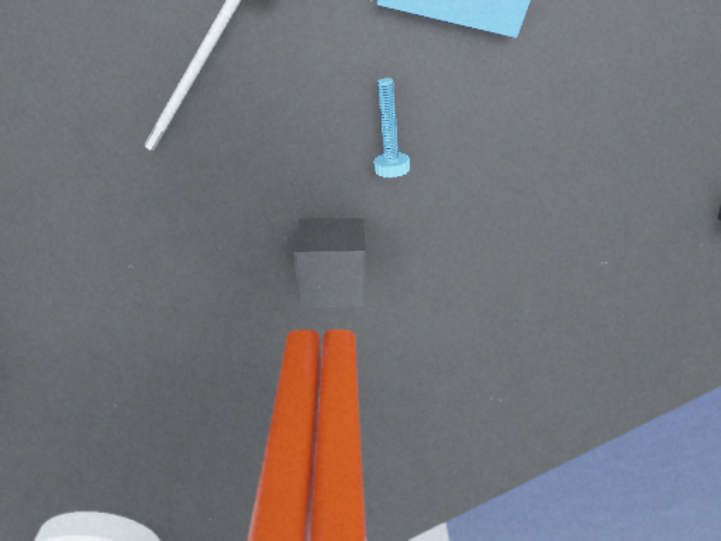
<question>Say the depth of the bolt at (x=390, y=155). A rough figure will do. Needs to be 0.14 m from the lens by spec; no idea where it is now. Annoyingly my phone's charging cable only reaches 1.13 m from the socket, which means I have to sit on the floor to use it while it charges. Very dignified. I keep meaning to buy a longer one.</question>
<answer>The distance between the lens and the bolt at (x=390, y=155) is 0.21 m.</answer>
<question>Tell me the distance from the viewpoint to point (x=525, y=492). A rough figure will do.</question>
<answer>The distance between the lens and point (x=525, y=492) is 1.79 m.</answer>
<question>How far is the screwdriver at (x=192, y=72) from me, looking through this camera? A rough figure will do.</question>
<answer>The distance between the lens and the screwdriver at (x=192, y=72) is 0.18 m.</answer>
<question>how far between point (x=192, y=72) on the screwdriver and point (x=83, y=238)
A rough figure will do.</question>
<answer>A string stretched from point (x=192, y=72) on the screwdriver to point (x=83, y=238) would measure 0.1 m.</answer>
